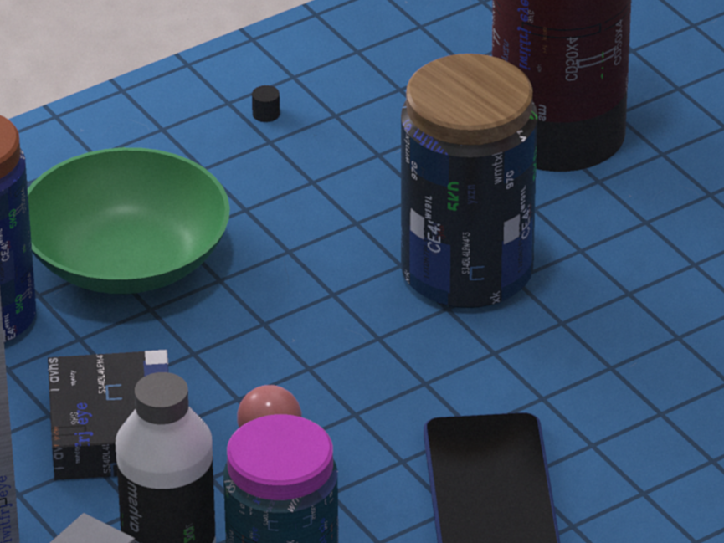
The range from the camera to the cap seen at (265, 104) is 2.73m.
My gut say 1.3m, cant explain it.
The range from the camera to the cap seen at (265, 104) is 2.73m.
